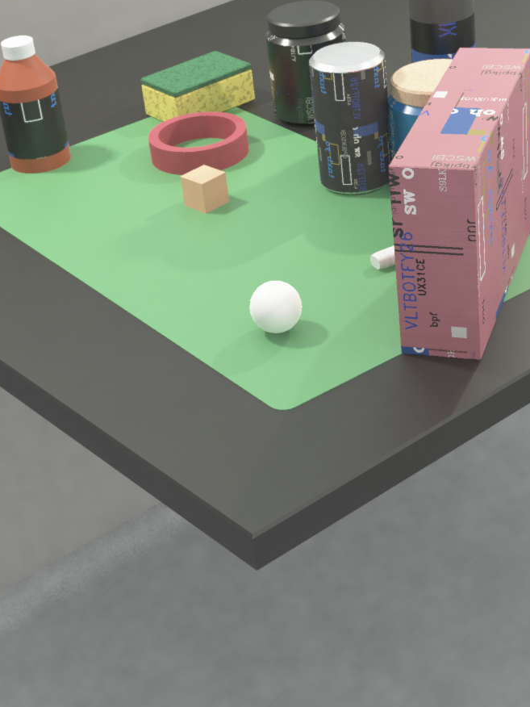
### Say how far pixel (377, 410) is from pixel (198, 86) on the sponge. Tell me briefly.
Straight-line distance, pixel (198, 86) on the sponge to pixel (377, 410): 57 cm.

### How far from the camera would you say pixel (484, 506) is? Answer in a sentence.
Pixel (484, 506) is at a depth of 201 cm.

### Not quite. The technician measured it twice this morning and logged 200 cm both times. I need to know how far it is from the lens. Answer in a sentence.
The distance between the lens and pixel (484, 506) is 200 cm.

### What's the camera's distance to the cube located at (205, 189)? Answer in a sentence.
The distance between the lens and the cube located at (205, 189) is 131 cm.

